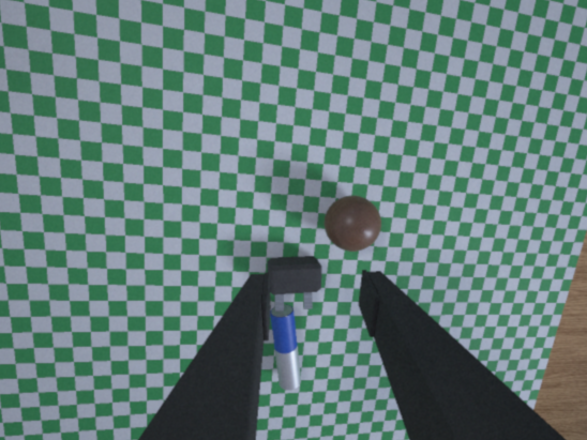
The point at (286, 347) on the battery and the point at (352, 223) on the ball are 11cm apart.
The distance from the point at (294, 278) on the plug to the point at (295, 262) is 1.1cm.
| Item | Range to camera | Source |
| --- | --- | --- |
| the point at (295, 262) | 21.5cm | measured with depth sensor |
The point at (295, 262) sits 21.5cm from the camera.
